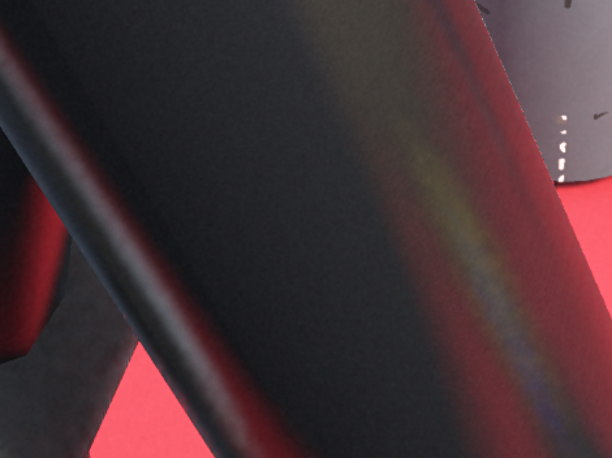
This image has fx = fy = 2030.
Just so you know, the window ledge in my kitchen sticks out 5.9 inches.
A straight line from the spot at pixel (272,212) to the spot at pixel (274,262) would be 0.4 inches long.
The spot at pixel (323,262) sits 11.4 inches from the camera.
